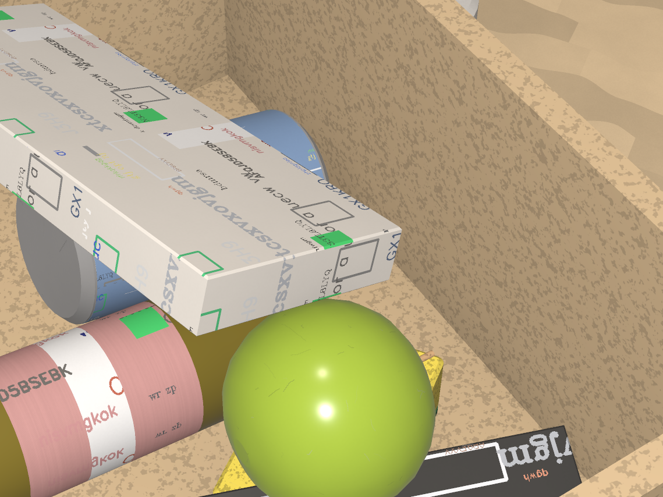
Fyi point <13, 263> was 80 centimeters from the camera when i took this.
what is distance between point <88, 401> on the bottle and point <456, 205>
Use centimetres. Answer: ~21.1 cm
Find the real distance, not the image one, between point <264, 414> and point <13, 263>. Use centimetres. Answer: ~30.5 cm
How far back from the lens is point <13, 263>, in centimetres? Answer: 80 cm
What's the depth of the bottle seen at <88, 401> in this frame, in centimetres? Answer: ~61.5 cm
